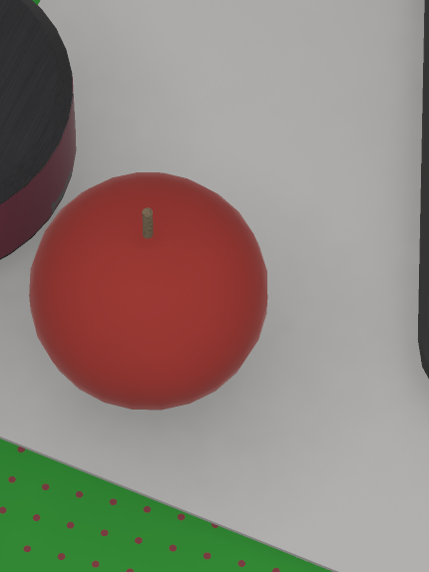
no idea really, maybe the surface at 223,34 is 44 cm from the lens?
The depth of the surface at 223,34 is 72.6 cm.
